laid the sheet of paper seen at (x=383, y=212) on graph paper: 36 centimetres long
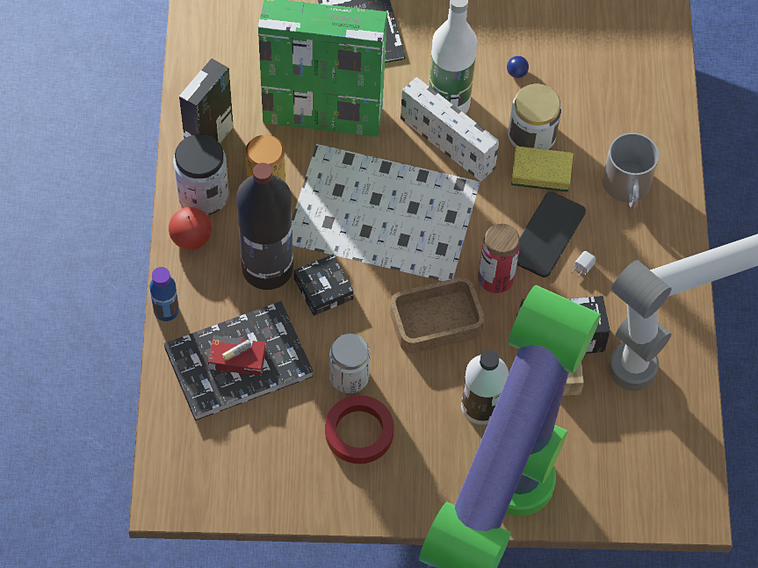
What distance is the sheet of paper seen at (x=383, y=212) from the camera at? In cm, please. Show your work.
Real size = 36.0 cm (from the question)
Opposite edges: (300, 193), (465, 232)
Size in the image = sqrt((465 - 300)**2 + (232 - 193)**2) = 170 px
Focal length ~ 1940 px
Distance = focal length * real size / size in the image = 1940 * 36.0 / 170 = 410.8 cm
